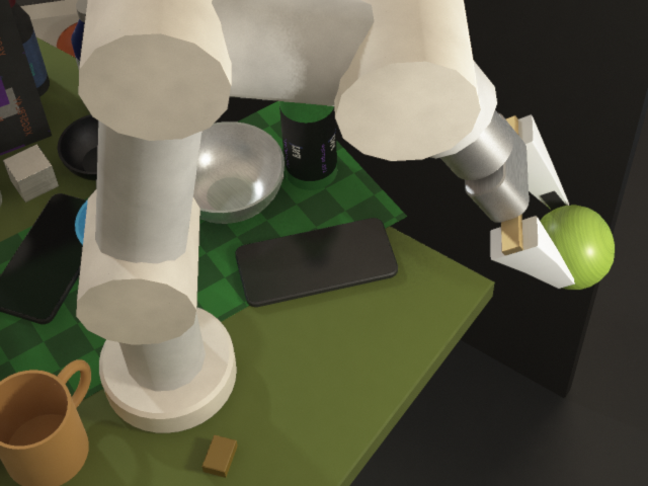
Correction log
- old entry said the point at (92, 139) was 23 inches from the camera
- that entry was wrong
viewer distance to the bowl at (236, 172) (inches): 50.5
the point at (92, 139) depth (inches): 51.7
